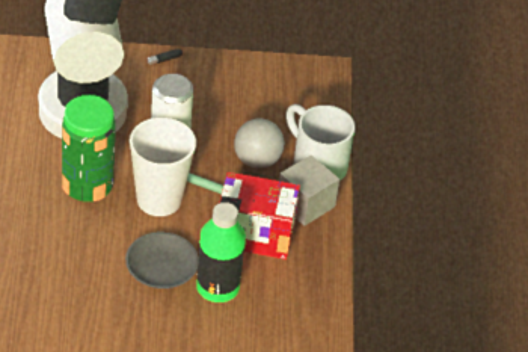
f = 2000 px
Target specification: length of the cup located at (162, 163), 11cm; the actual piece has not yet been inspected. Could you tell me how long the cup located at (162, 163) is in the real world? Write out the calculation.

Distance ≈ 263.1 cm
Edge pixels: (162, 118), (162, 215)
Apparent size = 215 − 118 = 97 px
Physical size = distance × apparent size / focal length = 263.1 × 97 / 2000 = 12.8 cm
